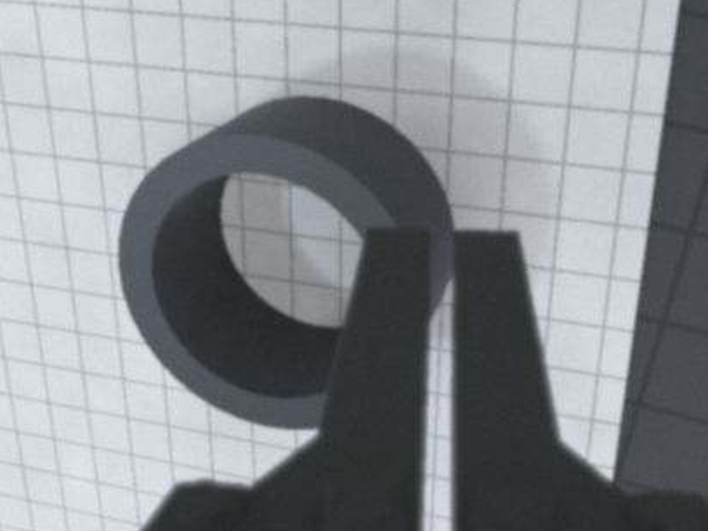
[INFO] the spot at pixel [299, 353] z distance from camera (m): 0.303
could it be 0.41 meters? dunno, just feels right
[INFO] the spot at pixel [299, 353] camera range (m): 0.303
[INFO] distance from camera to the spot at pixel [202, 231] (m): 0.301
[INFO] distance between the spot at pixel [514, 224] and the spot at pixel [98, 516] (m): 0.242
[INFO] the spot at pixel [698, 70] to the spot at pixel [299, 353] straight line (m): 0.163
